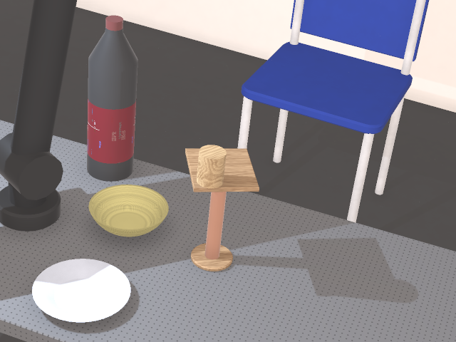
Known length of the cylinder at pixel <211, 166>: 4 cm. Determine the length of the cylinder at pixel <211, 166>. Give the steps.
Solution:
True size ≈ 4.0 cm (as stated)
So the length is 4.0 cm.
